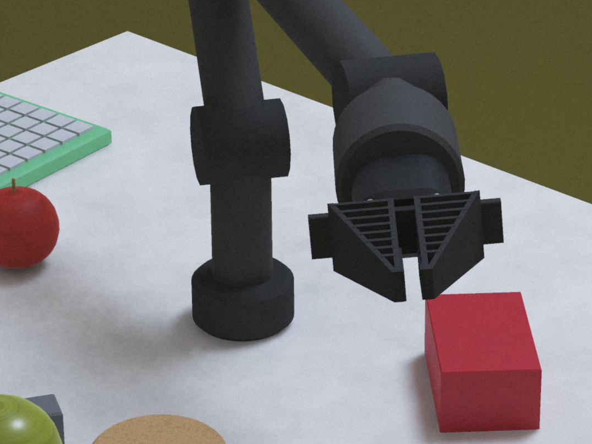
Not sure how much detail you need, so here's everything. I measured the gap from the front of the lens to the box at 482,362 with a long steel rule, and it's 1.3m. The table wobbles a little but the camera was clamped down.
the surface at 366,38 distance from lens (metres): 1.24
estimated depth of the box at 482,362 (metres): 1.3
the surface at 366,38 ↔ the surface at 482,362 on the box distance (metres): 0.18
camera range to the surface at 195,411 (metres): 1.33
